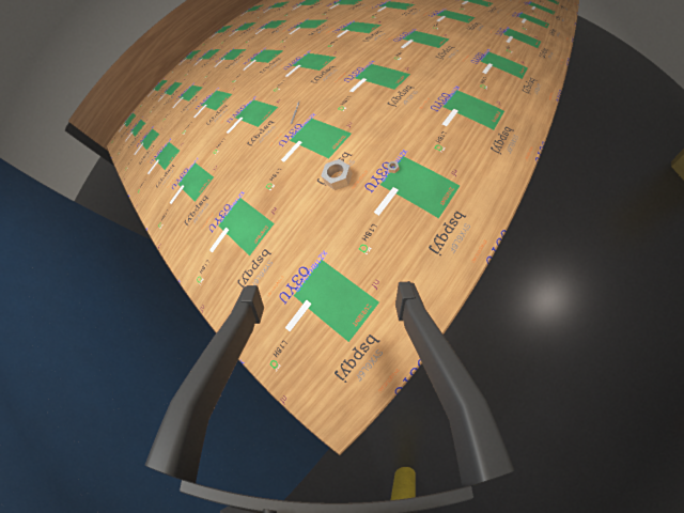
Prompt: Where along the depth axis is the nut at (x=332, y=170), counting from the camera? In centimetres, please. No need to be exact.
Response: 33 cm

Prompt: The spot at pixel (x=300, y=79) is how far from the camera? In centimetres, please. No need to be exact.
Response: 42 cm

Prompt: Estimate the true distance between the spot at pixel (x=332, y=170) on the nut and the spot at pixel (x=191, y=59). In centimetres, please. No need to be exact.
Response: 85 cm

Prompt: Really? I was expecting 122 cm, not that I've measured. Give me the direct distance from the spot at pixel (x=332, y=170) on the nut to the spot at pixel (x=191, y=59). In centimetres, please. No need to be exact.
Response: 85 cm

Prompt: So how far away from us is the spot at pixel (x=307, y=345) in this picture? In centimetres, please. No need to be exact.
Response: 27 cm

